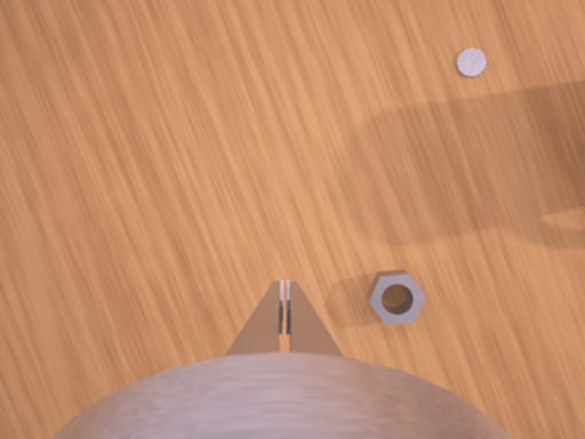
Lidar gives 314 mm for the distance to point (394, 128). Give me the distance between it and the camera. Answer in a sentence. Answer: The range from the camera to point (394, 128) is 314 mm.
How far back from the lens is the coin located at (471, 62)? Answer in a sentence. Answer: The camera depth at the coin located at (471, 62) is 303 mm.
